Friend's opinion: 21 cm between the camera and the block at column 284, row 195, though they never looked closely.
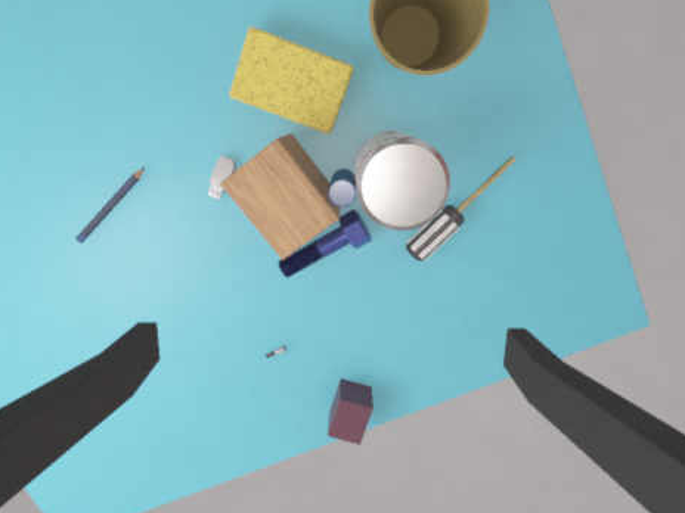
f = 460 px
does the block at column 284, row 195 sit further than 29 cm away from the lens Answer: Yes.
